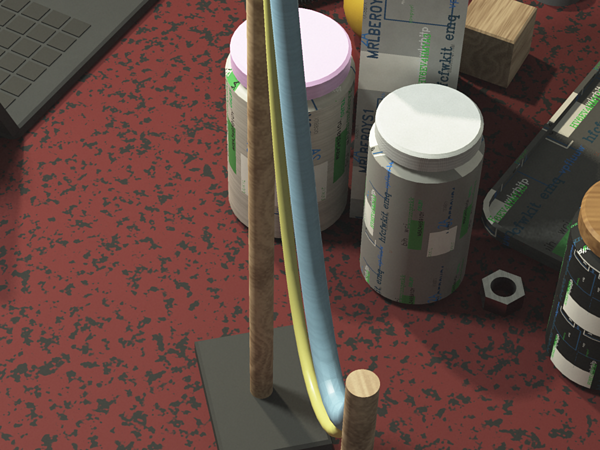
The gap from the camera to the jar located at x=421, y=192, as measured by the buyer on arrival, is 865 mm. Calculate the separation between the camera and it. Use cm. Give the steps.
Distance from the camera ≈ 86.5 cm (from the question)
No estimate is needed, so the answer is 86.5 cm.
